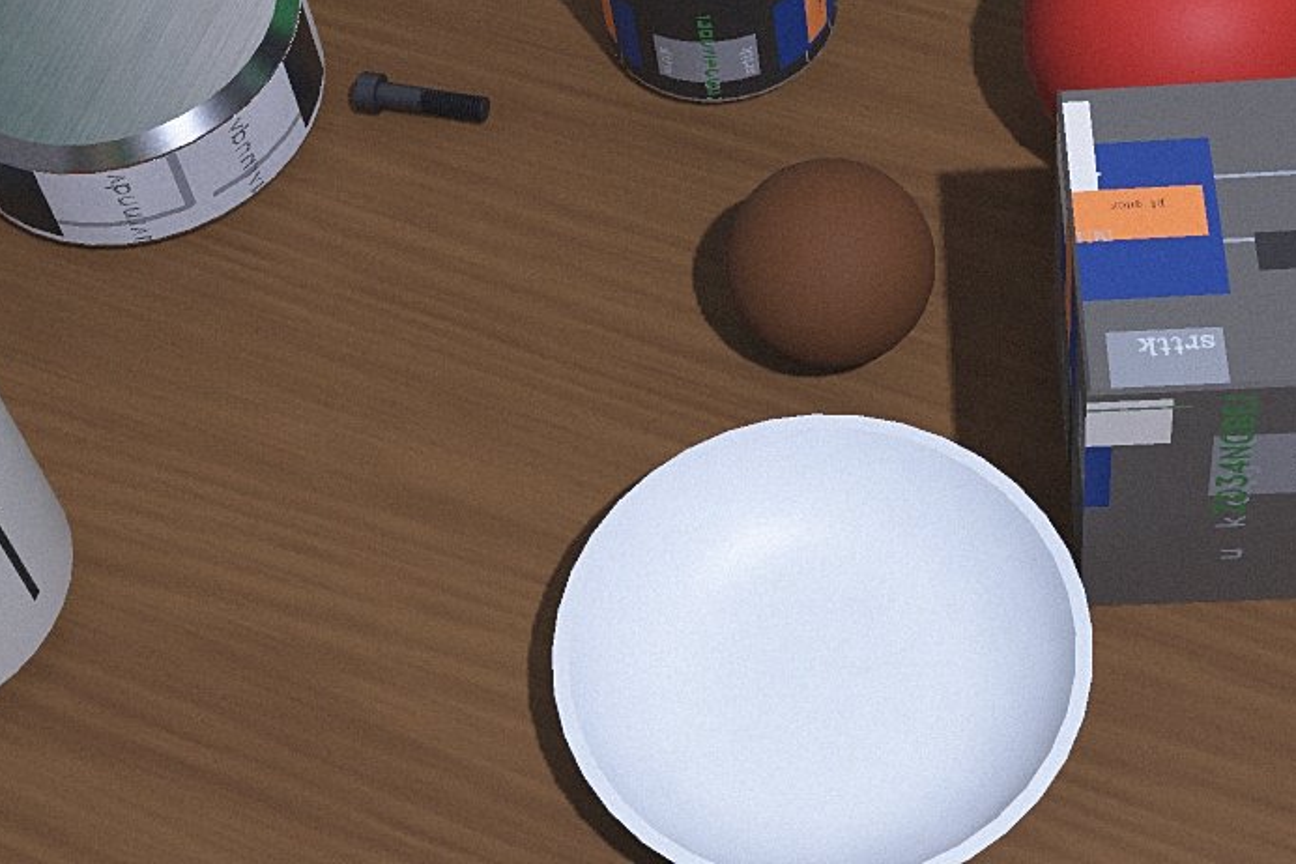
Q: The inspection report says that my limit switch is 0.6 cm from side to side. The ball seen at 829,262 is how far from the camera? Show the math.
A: True size ~ 4.2 cm
Endpoints: (724, 264), (934, 264)
Size in the image = 934 - 724 = 210 px
Focal length ~ 2640 px
Distance = focal length * true size / size in the image = 2640 * 4.2 / 210 = 52.8 cm
